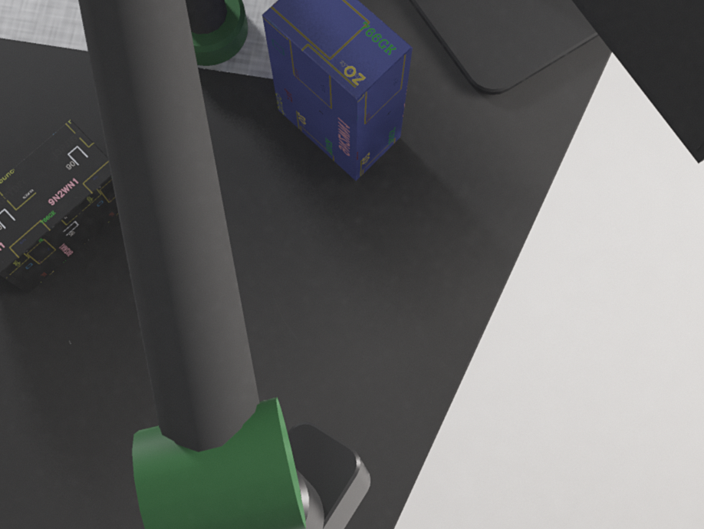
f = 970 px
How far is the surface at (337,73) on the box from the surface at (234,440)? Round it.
approximately 0.37 m
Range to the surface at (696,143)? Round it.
approximately 0.75 m
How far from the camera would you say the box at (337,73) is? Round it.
approximately 0.7 m
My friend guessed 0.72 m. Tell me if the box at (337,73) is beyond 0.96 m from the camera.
no
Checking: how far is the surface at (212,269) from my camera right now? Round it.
approximately 0.4 m
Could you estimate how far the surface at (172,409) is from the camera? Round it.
approximately 0.4 m
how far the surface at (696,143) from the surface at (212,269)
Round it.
approximately 0.49 m
